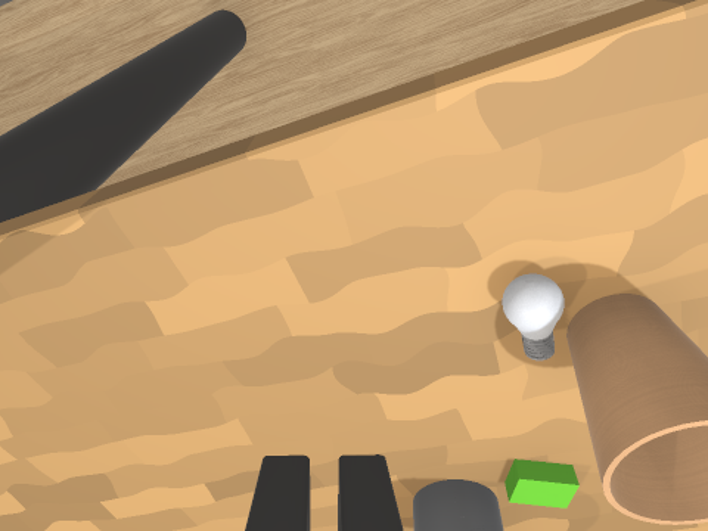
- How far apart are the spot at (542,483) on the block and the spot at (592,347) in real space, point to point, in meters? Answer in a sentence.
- Measured point to point, the spot at (542,483) on the block and the spot at (592,347) are 0.145 metres apart.
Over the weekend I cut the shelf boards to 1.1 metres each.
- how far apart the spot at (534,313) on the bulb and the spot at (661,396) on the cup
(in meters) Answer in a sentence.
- The direct distance between the spot at (534,313) on the bulb and the spot at (661,396) on the cup works out to 0.065 metres.
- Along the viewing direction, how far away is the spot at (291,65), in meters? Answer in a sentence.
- Seen from the camera, the spot at (291,65) lies at a depth of 1.109 metres.
